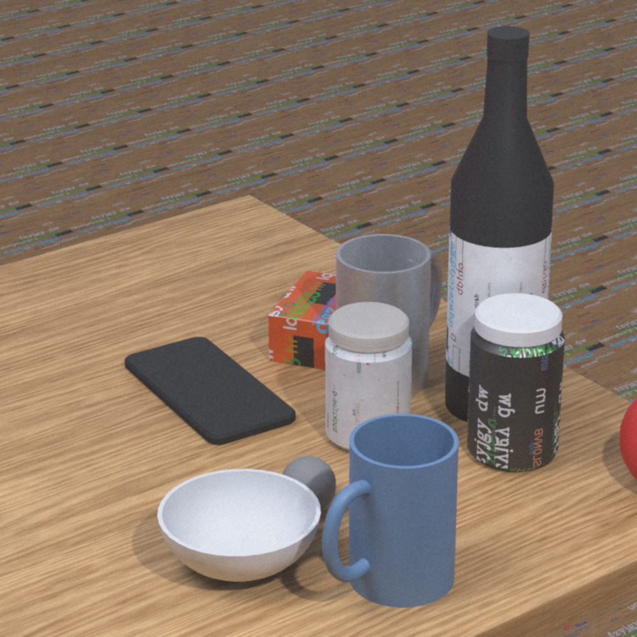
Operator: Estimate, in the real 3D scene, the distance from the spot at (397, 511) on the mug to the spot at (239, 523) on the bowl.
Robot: 0.15 m
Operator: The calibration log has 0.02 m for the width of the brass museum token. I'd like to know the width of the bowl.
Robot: 0.11 m
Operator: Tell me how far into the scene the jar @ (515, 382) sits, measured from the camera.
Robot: 1.37 m
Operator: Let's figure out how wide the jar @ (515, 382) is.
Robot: 0.07 m
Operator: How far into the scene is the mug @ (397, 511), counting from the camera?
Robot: 1.23 m
